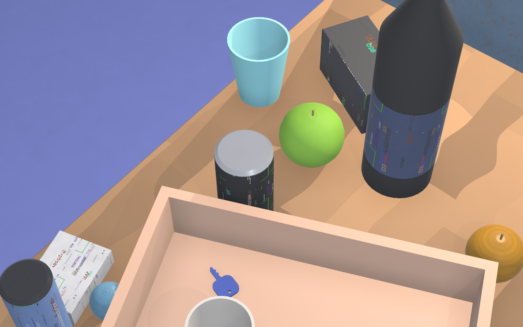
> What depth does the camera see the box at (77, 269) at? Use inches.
roughly 39.1 inches
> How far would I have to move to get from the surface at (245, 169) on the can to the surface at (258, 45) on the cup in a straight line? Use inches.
roughly 10.4 inches
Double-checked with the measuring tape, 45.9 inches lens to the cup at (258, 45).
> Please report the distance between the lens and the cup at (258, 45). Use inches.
45.9 inches
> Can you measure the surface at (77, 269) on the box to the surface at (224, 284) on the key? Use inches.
roughly 6.6 inches
